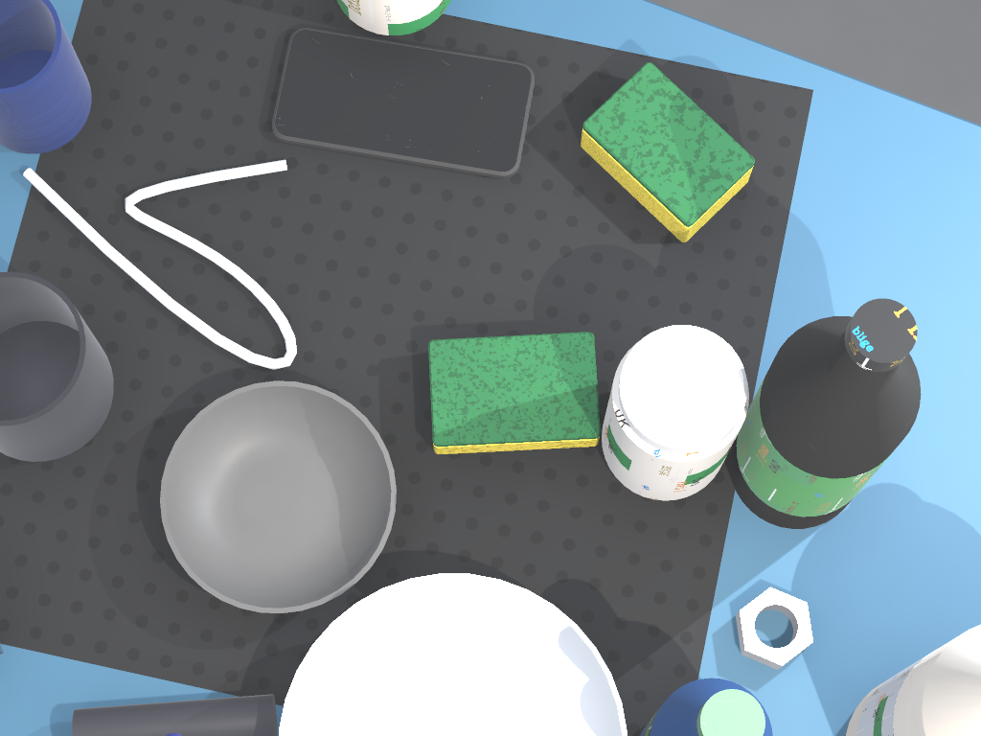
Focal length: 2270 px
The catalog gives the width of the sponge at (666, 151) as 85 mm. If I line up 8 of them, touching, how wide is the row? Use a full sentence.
It works out to 680 mm.
